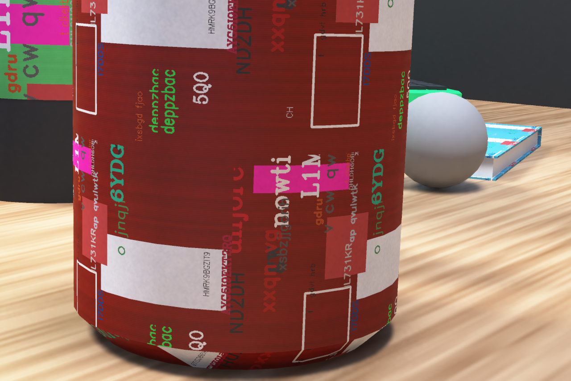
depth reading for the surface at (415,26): 0.93 m
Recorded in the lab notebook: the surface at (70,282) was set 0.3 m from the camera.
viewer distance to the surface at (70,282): 0.3 m
